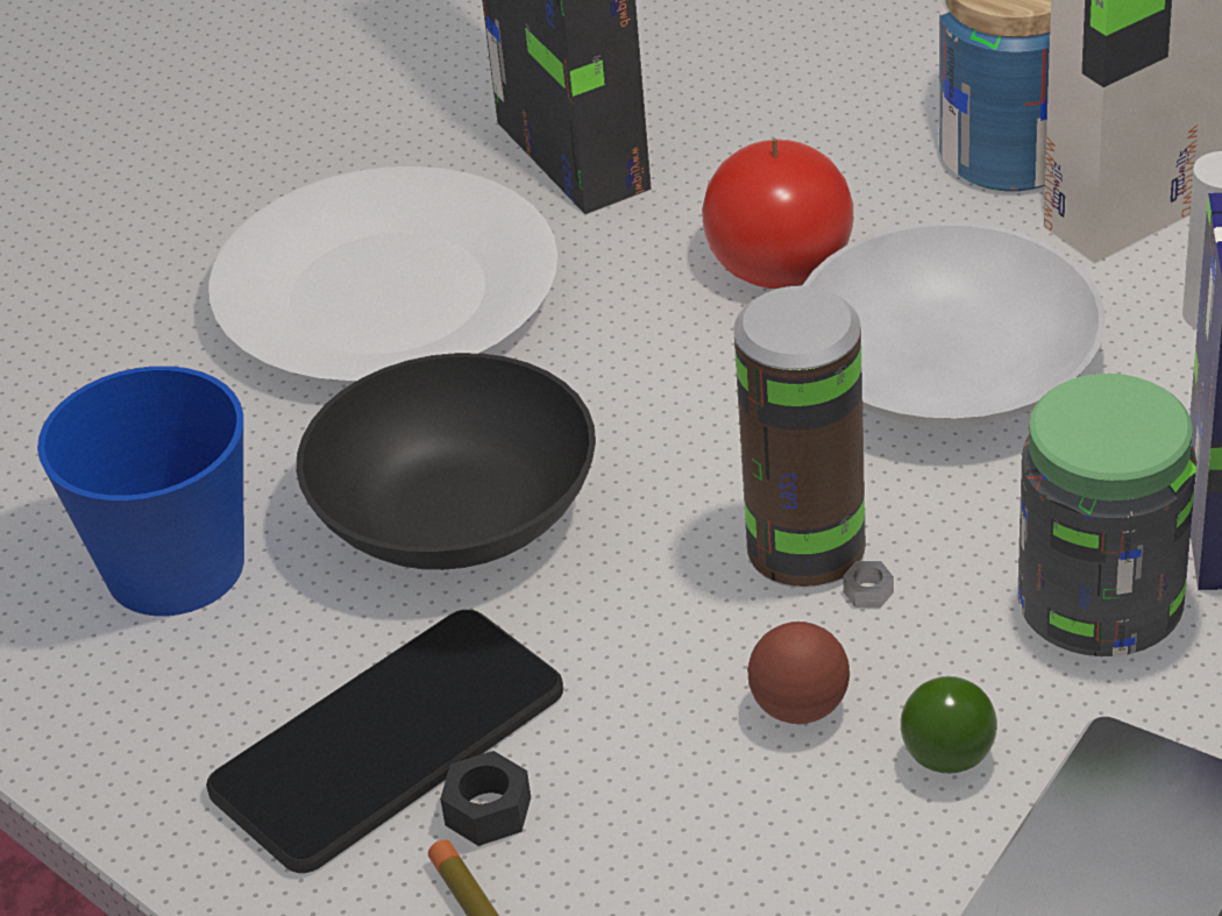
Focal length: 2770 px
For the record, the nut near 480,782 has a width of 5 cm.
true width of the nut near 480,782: 5 cm
